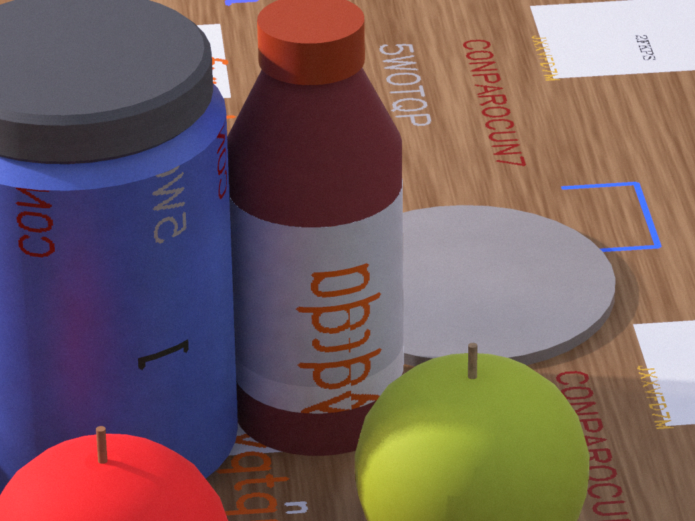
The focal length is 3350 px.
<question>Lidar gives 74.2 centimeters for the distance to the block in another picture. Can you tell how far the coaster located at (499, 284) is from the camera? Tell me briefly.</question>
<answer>Depth: 105.4 centimeters.</answer>
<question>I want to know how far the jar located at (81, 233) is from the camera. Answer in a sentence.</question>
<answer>That's 90 centimeters.</answer>
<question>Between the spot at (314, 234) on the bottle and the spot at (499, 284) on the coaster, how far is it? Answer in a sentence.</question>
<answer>My estimate is 12.7 centimeters.</answer>
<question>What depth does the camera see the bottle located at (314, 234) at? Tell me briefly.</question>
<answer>Around 94.2 centimeters.</answer>
